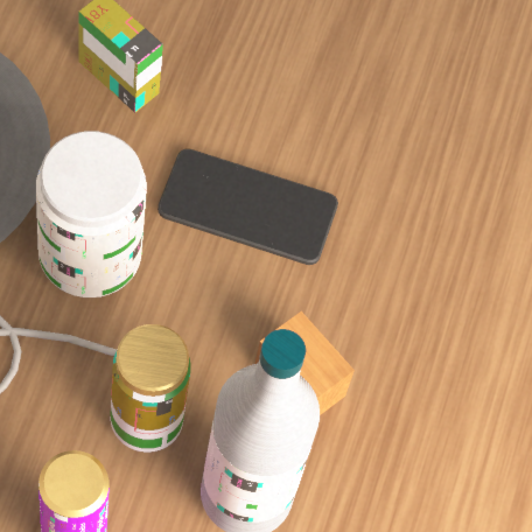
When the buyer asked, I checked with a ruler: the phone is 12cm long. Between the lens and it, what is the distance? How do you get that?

Physical size ≈ 12.0 cm (your figure)
Edges: (167, 180), (328, 232)
Size in the image = √((328 − 167)² + (232 − 180)²) = 169 px
Focal length ≈ 1880 px
Depth = focal length × physical size ÷ size in the image = 1880 × 12.0 ÷ 169 = 133.5 cm
